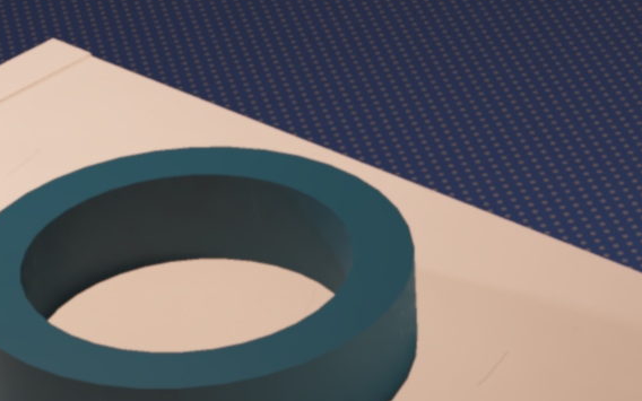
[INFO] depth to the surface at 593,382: 0.572 m
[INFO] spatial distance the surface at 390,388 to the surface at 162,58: 1.423 m
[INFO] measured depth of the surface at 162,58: 1.975 m
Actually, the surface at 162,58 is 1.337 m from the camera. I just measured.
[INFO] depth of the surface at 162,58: 1.337 m
